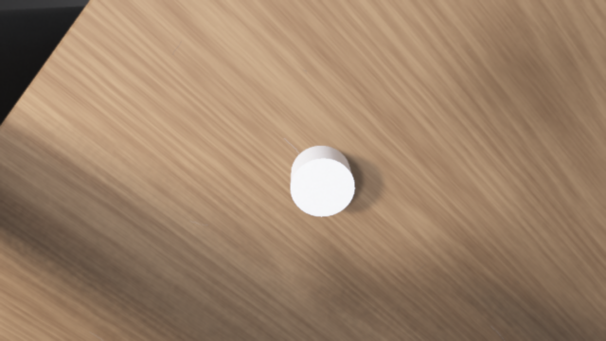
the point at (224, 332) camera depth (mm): 313
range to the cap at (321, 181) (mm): 238
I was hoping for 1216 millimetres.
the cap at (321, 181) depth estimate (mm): 238
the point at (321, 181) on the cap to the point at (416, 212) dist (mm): 77
